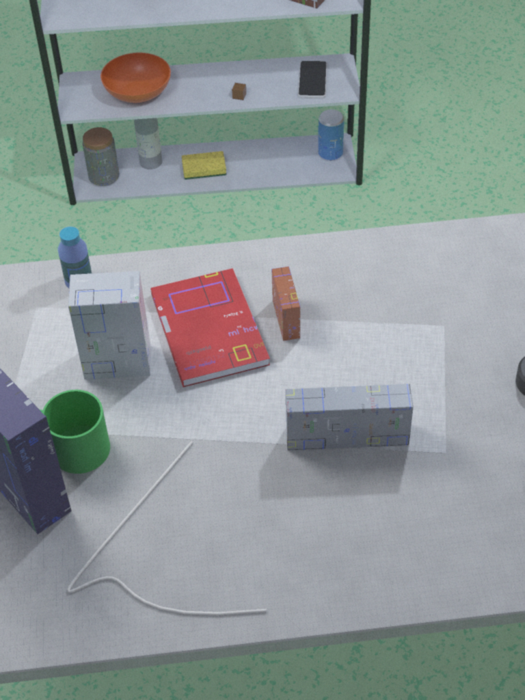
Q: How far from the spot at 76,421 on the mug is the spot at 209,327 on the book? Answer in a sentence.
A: Taking depth into account, the spot at 209,327 on the book and the spot at 76,421 on the mug are 0.25m apart.
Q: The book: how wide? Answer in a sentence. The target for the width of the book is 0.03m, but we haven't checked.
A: Edge to edge, the book spans 0.14m.
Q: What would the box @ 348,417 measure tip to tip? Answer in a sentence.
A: The true length of the box @ 348,417, not its pixel size, is 0.17m.
